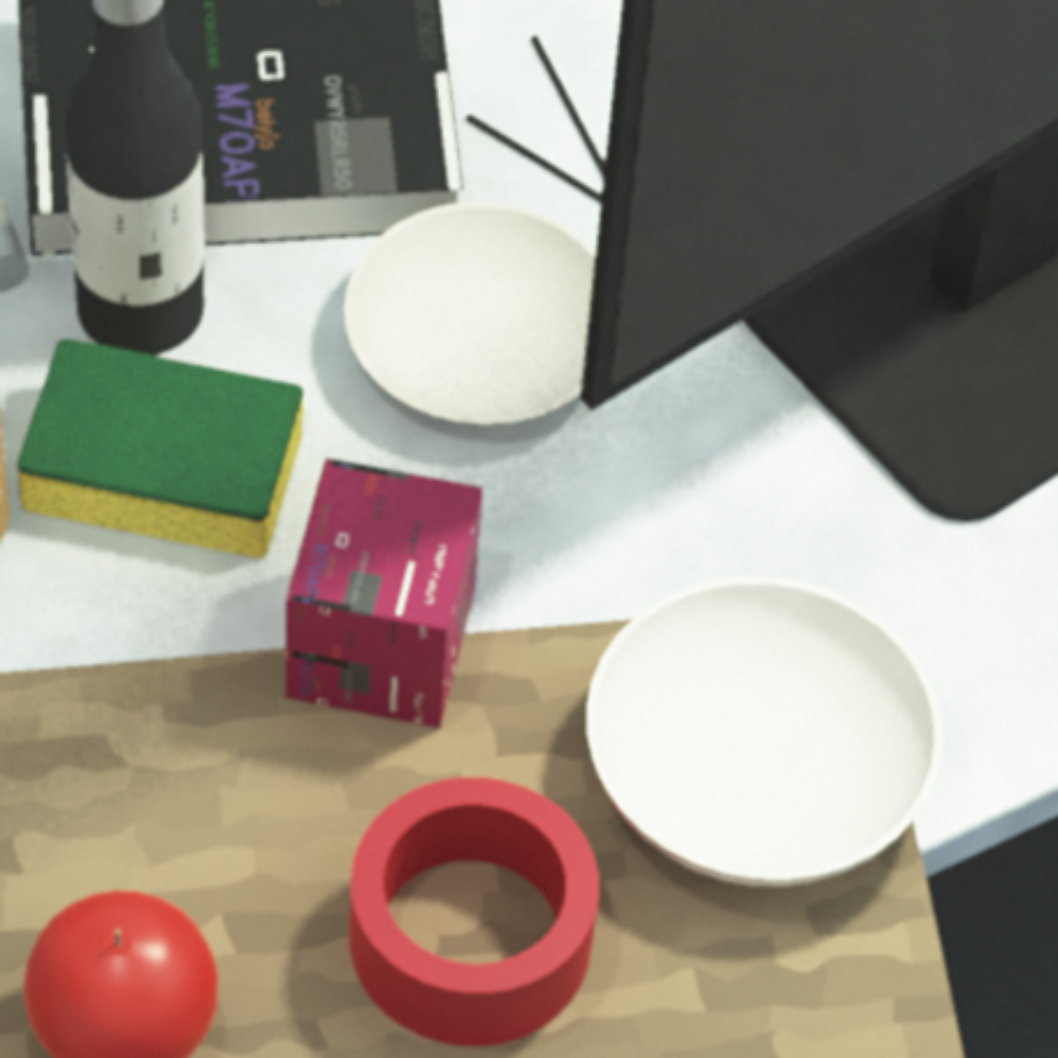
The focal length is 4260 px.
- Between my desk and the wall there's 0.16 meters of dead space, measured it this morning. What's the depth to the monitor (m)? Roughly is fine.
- 1.8 meters
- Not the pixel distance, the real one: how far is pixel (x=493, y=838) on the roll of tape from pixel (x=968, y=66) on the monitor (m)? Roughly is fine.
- 0.4 meters
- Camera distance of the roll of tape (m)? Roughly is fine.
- 1.8 meters
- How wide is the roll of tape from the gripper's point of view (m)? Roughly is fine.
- 0.1 meters
